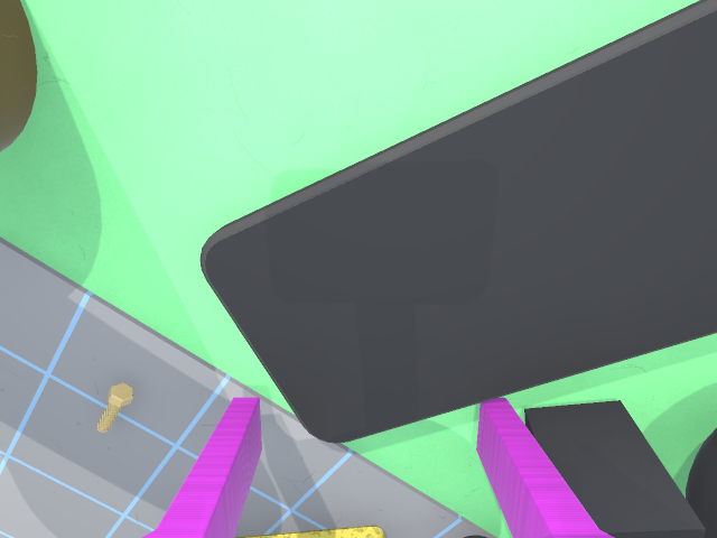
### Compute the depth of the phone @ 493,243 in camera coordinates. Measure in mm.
100mm

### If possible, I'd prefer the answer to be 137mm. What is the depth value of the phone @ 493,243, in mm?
100mm

